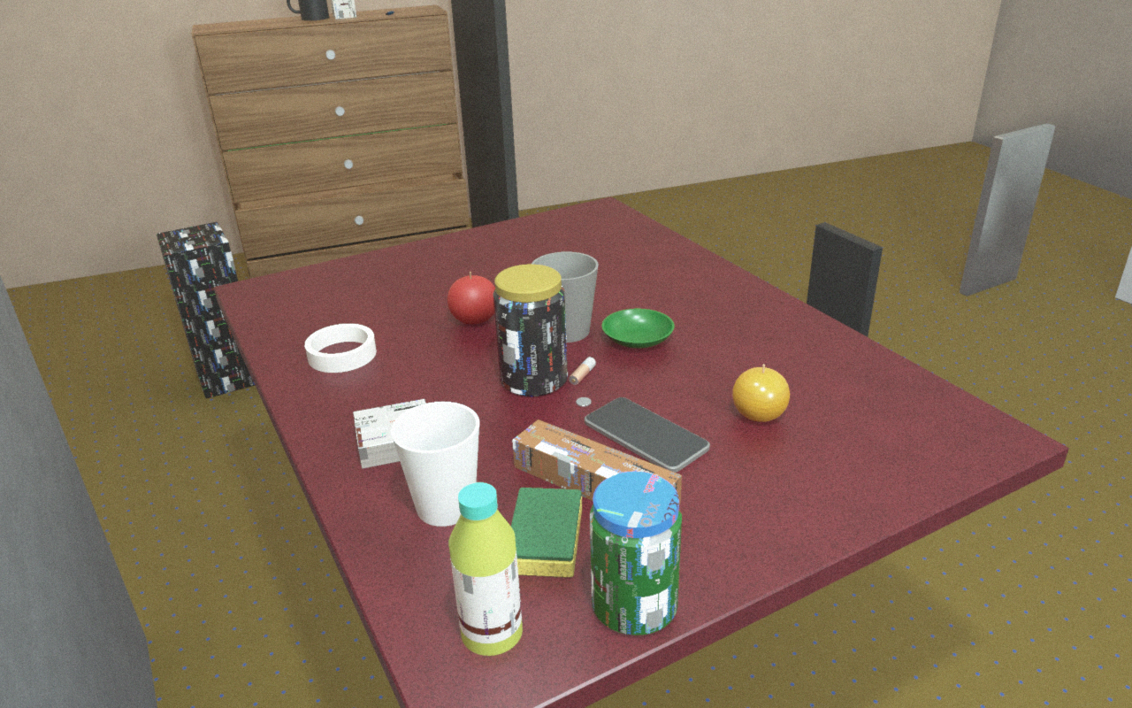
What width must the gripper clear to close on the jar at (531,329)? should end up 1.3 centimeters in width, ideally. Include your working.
Distance from the camera ≈ 102.9 cm
Opposite edges: (496, 331), (565, 329)
Size in pixels = √((565 - 496)² + (331 - 329)²) = 69 px
Focal length ≈ 850 px
Physical size = distance from the camera · size in pixels / focal length = 102.9 · 69 / 850 = 8.4 cm
